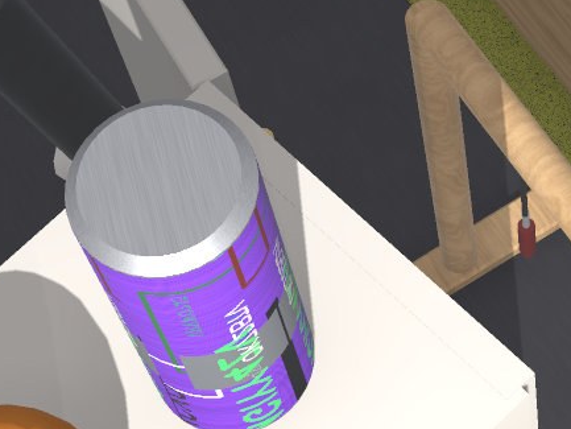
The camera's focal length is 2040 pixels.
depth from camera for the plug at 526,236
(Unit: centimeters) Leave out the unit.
112
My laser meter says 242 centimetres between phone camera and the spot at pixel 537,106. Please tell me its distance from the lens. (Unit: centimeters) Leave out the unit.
242
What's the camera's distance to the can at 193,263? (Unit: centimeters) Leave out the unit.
53
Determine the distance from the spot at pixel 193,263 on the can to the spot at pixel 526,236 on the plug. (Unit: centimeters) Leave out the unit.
60
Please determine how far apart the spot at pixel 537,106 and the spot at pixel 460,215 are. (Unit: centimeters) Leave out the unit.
120
